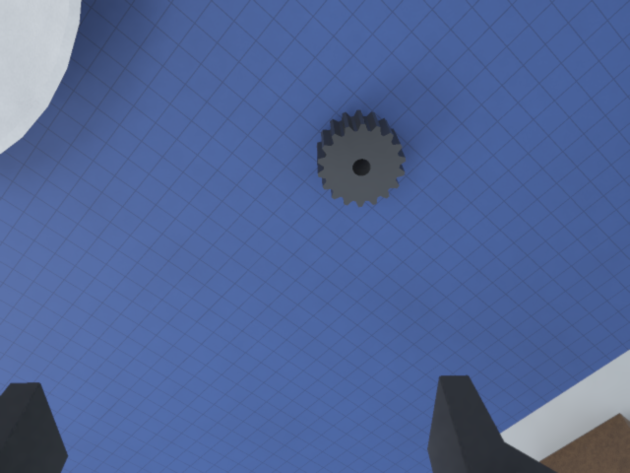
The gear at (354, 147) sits 170 mm from the camera.
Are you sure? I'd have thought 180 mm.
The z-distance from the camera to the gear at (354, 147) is 170 mm.
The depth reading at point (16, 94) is 156 mm.
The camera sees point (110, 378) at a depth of 240 mm.
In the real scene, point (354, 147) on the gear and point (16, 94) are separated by 103 mm, point to point.
